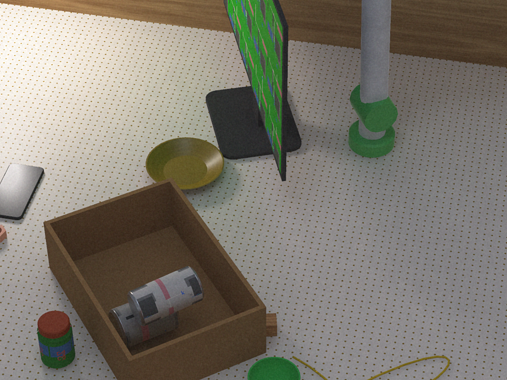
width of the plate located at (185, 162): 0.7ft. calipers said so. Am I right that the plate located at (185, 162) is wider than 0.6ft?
Yes
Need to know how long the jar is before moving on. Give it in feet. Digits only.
0.5
